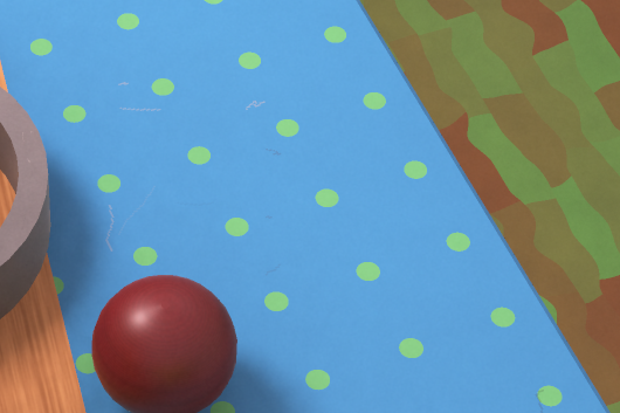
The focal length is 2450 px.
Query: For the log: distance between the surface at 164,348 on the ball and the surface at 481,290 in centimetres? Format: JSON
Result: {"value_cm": 10.9}
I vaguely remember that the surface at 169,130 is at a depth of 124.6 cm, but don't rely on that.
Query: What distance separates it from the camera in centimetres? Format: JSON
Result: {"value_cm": 74}
